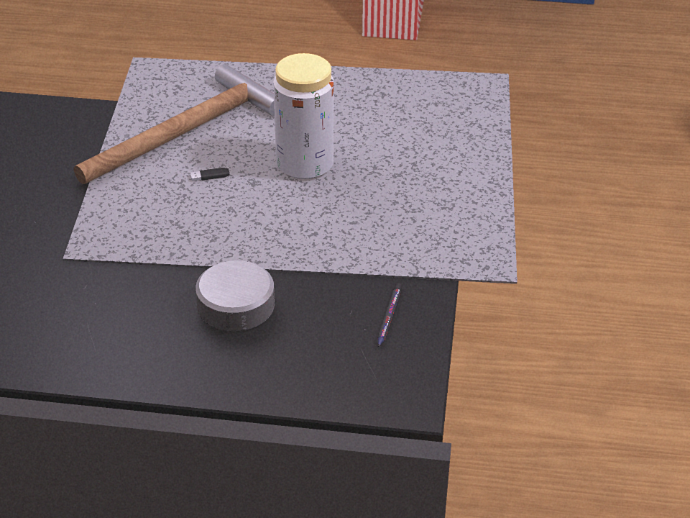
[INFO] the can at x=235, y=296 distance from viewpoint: 1.47m.
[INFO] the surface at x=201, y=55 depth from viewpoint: 3.3m.
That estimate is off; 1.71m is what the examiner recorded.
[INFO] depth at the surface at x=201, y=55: 1.71m.
